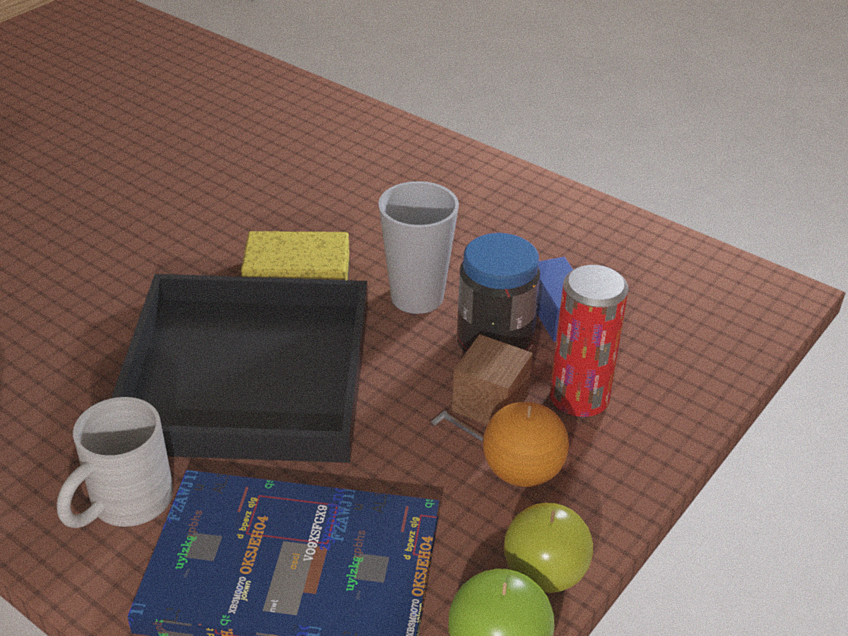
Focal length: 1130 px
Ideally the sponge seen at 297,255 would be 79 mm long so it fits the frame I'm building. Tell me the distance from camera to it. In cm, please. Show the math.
Physical size ≈ 10.2 cm
Opposite edges: (244, 255), (348, 255)
Size in the image = 348 − 244 = 104 px
Depth = focal length × physical size ÷ size in the image = 1130 × 10.2 ÷ 104 = 110.8 cm
